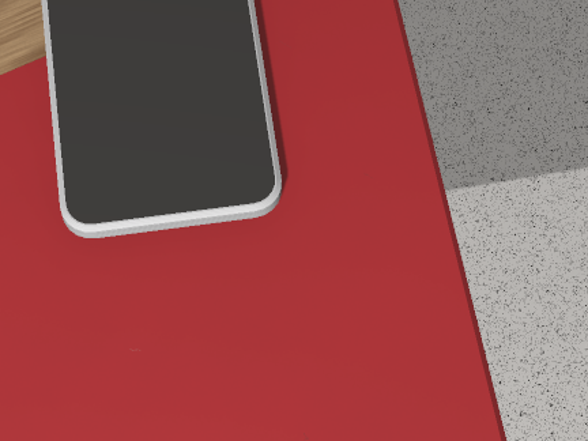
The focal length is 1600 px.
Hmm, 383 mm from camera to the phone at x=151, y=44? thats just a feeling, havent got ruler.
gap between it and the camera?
about 512 mm

